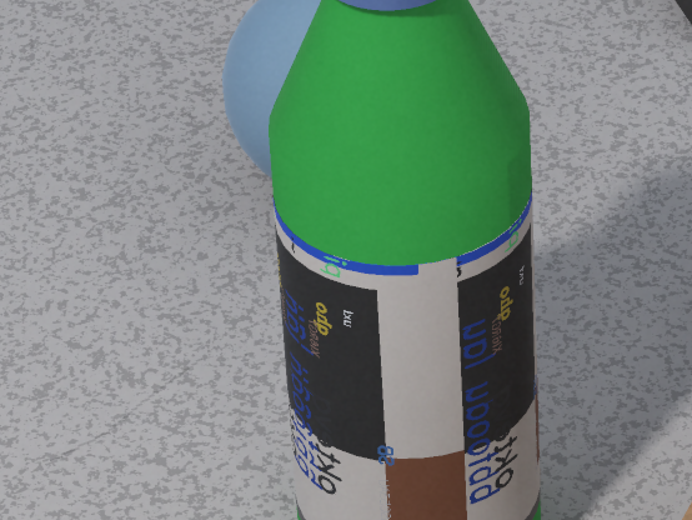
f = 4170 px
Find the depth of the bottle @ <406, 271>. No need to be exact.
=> 85 cm.
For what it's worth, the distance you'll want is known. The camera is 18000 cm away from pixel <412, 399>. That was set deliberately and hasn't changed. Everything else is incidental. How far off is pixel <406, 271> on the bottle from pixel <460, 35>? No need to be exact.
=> 5 cm.
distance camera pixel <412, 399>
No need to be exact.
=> It looks closer to 87 cm, so I'd double-check that 18000 cm.
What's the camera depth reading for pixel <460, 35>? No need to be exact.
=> 84 cm.
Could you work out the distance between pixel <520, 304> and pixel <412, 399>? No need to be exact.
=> 3 cm.
